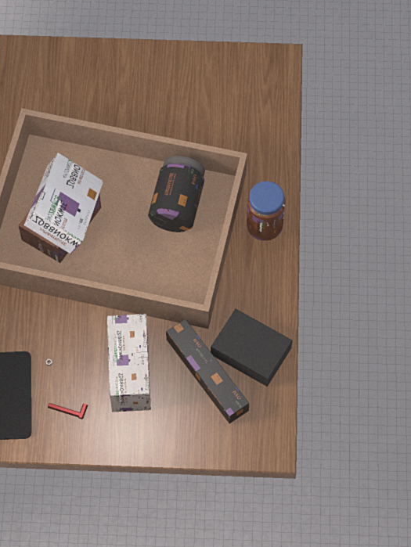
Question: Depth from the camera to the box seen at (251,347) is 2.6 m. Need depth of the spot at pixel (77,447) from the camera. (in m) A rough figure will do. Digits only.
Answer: 2.6

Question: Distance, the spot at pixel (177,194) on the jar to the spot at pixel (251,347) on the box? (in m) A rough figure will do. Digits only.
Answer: 0.3

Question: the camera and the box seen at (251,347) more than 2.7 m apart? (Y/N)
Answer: N

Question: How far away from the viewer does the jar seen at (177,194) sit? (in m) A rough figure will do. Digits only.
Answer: 2.7

